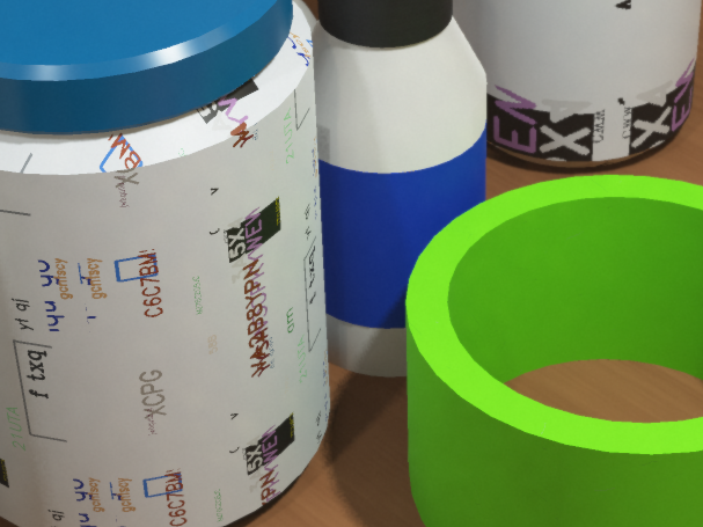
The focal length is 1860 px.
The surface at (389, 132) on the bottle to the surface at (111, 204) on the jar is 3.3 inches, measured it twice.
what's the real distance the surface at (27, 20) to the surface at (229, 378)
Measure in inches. approx. 3.4 inches
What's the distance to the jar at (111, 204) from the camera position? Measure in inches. approx. 13.7 inches
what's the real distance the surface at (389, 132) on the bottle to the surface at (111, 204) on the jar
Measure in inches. 3.3 inches
